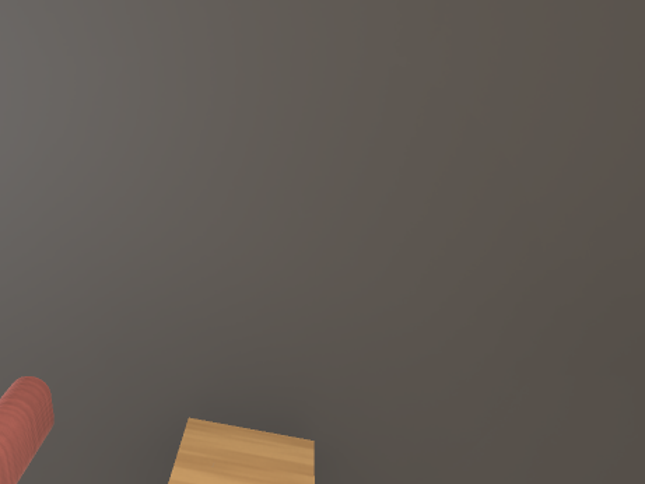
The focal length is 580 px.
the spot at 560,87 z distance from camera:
10 cm
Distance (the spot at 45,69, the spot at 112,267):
4 cm
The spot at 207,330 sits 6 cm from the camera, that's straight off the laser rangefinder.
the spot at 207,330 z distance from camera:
6 cm
